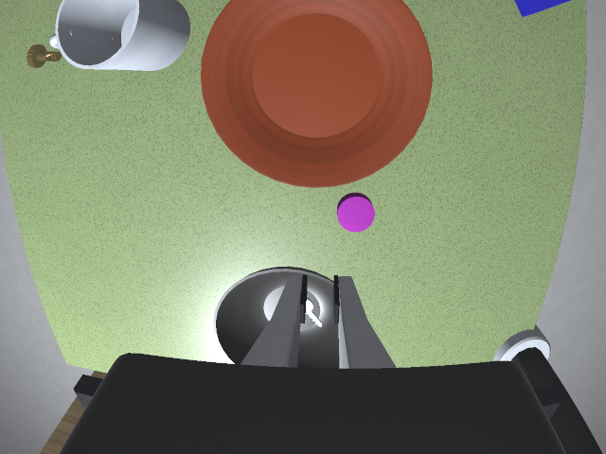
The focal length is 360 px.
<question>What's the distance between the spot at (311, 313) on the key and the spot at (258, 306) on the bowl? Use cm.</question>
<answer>6.5 cm</answer>
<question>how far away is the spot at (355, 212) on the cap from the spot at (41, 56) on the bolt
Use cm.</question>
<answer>40.8 cm</answer>
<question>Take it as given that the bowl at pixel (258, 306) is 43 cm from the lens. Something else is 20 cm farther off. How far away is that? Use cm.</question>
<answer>63 cm</answer>
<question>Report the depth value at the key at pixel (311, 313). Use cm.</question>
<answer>42.5 cm</answer>
